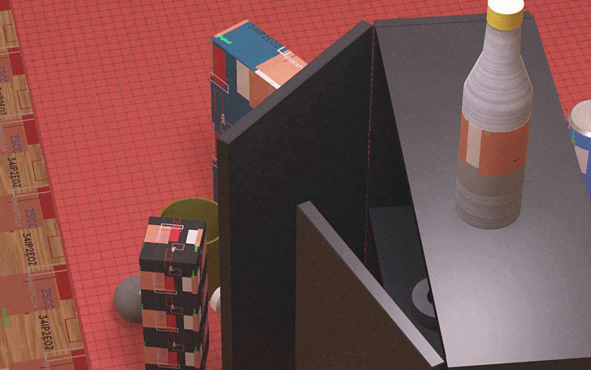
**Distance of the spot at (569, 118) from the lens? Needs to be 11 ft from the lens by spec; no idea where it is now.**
Its depth is about 8.8 ft.

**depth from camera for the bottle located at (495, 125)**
Estimated at 6.1 ft.

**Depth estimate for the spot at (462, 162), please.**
About 6.3 ft from the camera.

